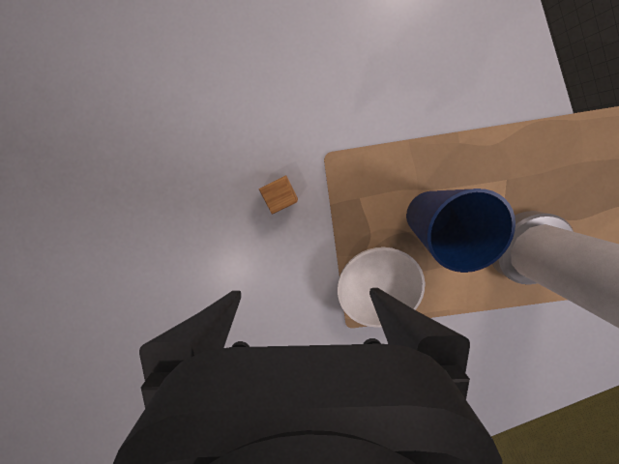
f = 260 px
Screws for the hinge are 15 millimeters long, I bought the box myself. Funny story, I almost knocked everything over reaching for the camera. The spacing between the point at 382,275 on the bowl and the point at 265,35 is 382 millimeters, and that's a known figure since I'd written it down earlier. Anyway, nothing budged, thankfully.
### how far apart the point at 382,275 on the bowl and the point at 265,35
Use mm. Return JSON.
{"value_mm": 382}

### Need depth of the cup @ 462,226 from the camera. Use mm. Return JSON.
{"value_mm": 372}

